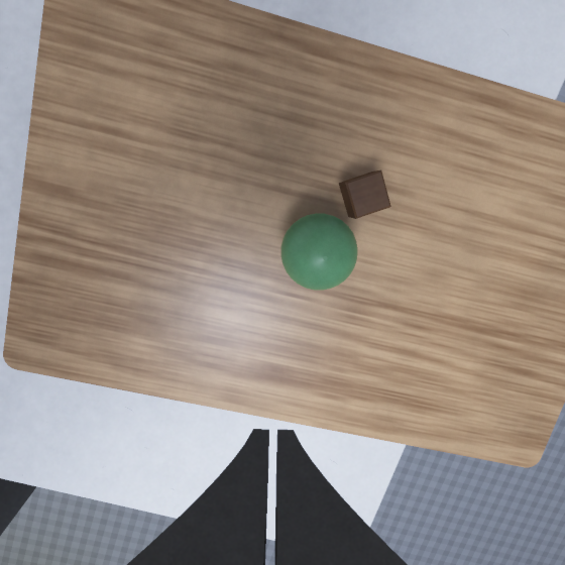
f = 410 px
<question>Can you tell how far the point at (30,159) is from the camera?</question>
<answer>318 mm</answer>
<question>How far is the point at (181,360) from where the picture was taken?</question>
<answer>362 mm</answer>
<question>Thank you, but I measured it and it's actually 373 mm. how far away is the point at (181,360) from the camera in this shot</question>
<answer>373 mm</answer>
